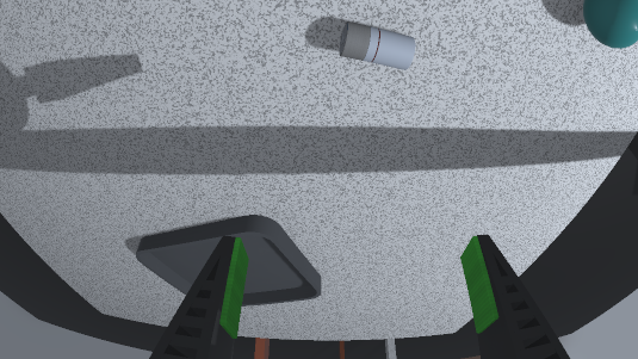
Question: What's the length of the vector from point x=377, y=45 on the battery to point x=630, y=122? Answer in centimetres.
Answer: Around 34.5 centimetres.

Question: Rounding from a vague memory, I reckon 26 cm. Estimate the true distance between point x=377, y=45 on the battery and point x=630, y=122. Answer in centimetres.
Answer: About 34.5 centimetres apart.

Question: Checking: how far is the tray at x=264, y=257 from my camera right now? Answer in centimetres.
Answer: The camera is 45.6 centimetres from the tray at x=264, y=257.

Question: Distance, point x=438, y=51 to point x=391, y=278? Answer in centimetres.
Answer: Approximately 38.3 centimetres.

